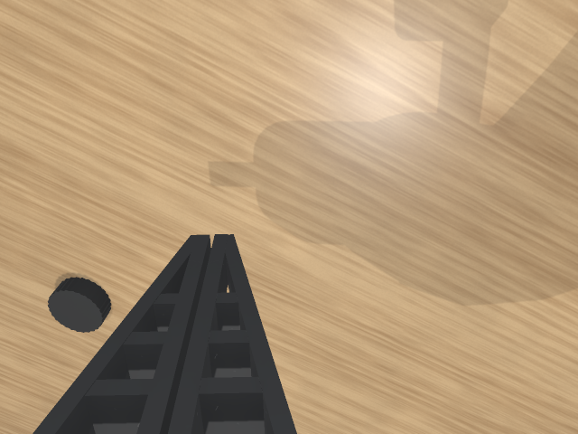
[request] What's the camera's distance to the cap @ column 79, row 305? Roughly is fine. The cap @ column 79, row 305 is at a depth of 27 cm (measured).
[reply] 27 cm
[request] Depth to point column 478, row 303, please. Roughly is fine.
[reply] About 24 cm
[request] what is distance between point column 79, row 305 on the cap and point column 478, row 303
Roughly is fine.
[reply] About 21 cm
